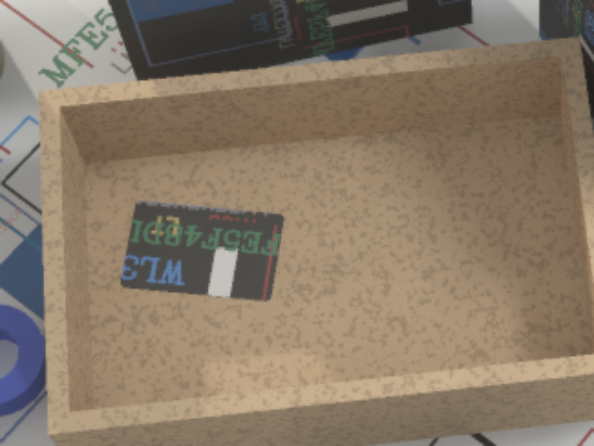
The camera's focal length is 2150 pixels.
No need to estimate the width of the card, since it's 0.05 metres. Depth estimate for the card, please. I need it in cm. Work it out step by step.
Real size ≈ 5.0 cm (as stated)
Opposite edges: (198, 293), (206, 207)
Size in pixels = √((206 - 198)² + (293 - 207)²) = 86 px
Depth = focal length × real size / size in pixels = 2150 × 5.0 / 86 = 125.0 cm
